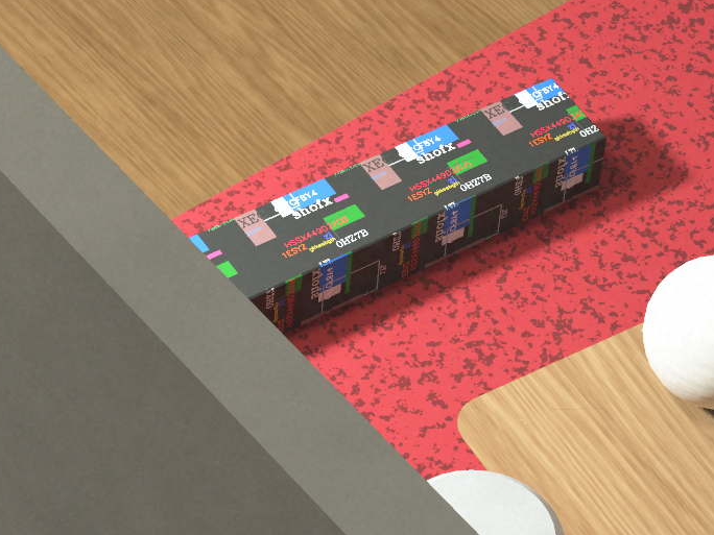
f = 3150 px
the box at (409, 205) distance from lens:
1.389 metres
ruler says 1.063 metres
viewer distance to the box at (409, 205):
1.063 metres
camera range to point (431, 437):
1.035 metres
